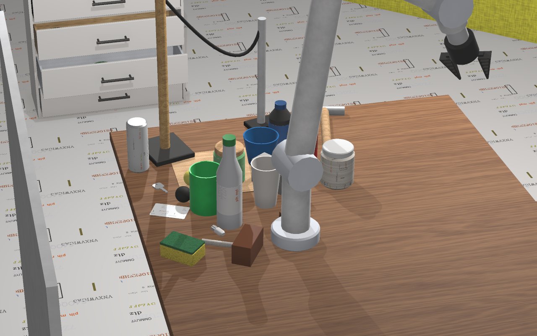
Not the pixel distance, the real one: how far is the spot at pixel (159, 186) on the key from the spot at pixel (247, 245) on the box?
Approx. 1.3 ft.

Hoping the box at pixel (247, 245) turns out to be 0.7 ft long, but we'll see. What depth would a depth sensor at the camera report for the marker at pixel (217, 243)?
Approx. 9.8 ft.

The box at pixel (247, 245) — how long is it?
Approx. 0.3 ft.

